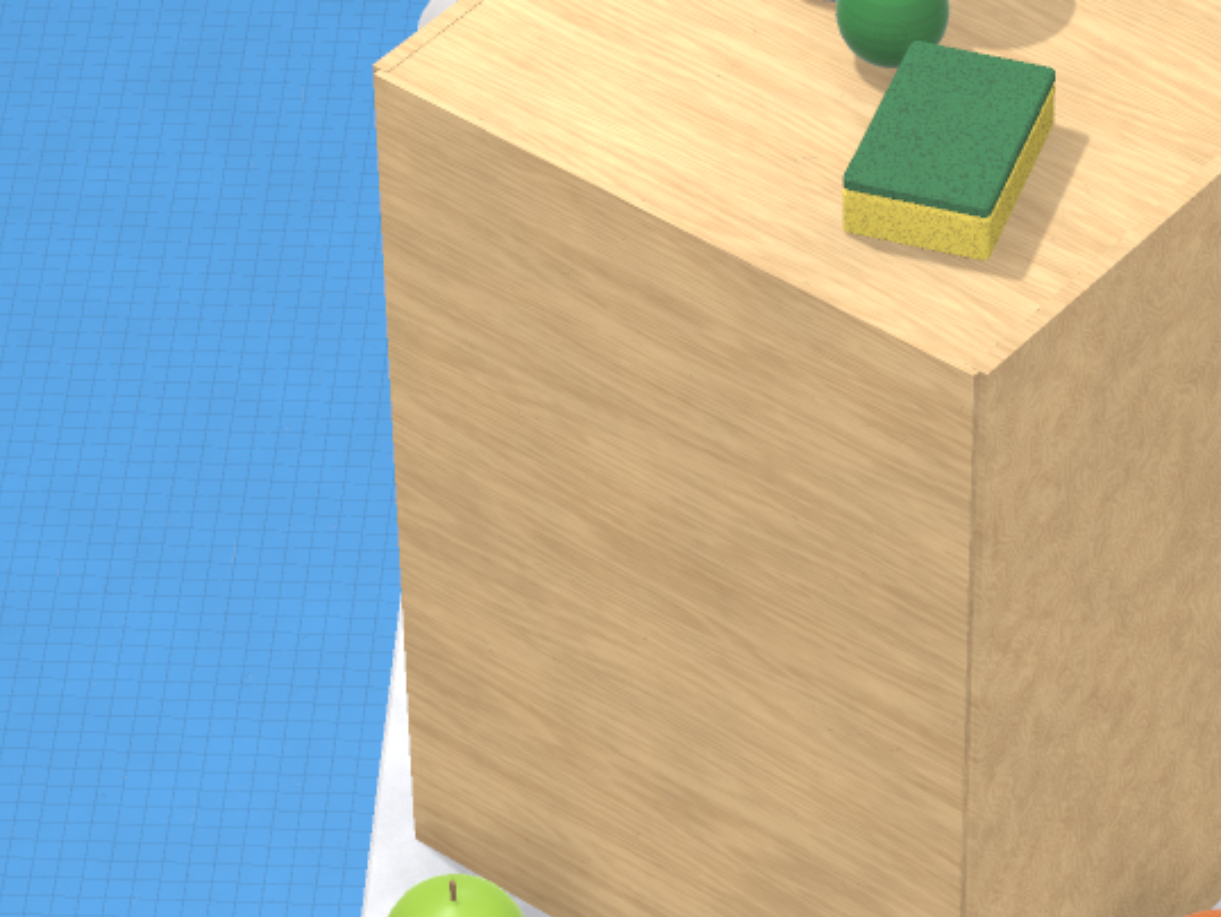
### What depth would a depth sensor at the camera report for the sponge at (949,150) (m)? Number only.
2.48

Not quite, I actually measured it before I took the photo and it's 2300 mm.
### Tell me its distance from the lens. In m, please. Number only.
2.3

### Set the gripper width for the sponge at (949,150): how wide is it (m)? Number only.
0.06

